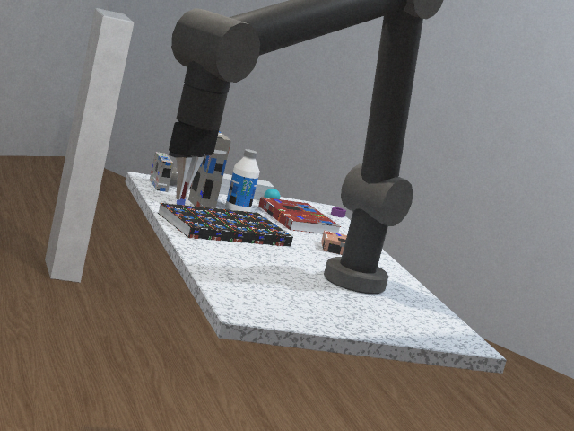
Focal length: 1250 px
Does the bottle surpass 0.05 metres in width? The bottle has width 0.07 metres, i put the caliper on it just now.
Yes
